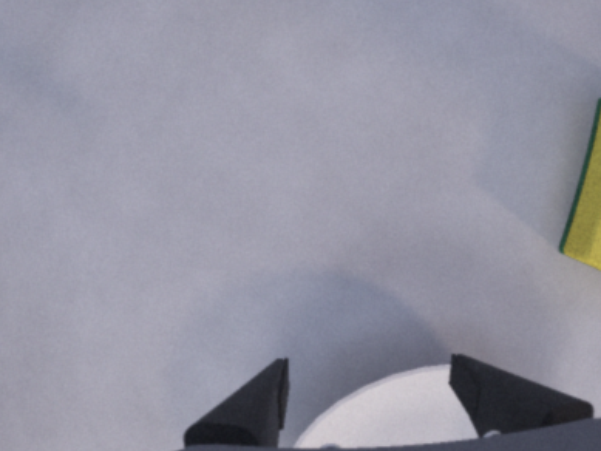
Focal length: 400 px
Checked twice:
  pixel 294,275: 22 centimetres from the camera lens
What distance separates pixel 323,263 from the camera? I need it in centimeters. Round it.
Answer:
22
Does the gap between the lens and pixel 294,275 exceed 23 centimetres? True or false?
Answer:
false
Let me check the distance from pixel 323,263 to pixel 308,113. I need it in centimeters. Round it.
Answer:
8
